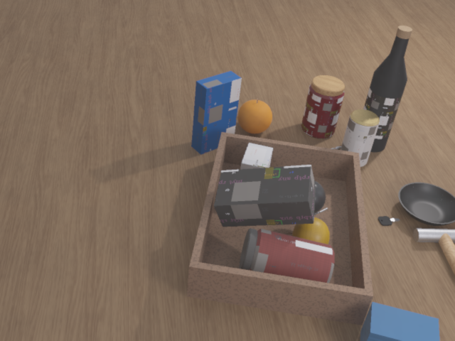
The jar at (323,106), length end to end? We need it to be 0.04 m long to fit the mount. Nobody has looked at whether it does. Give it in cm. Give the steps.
Distance from the camera ≈ 137.1 cm
Edge pixels: (315, 137), (330, 76)
Apparent span = √((330 − 315)² + (137 − 76)²) = 63 px
Focal length ≈ 570 px
Real span = distance from the camera × apparent span / focal length = 137.1 × 63 / 570 = 15.2 cm
